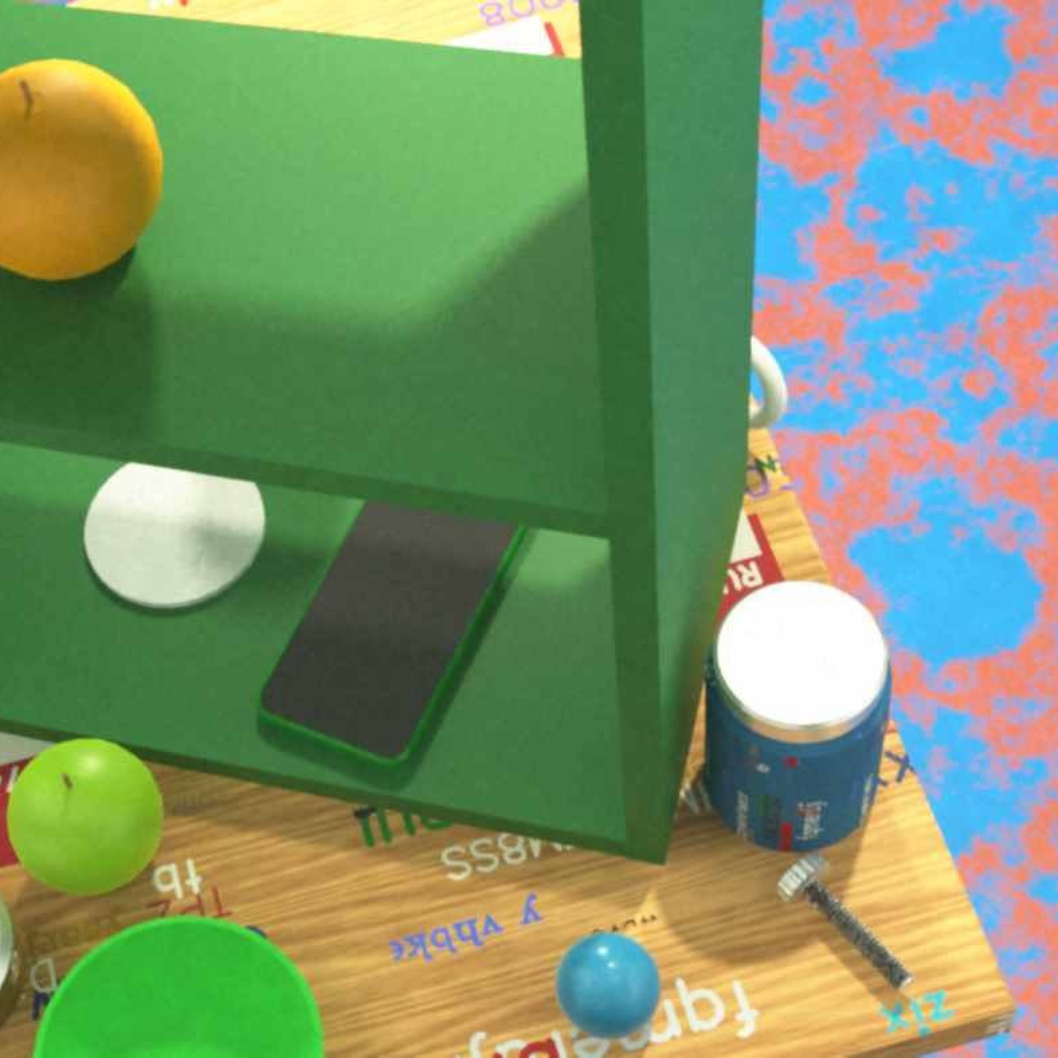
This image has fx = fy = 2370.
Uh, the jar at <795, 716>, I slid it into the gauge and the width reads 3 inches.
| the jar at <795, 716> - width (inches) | 3 |
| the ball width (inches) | 2 |
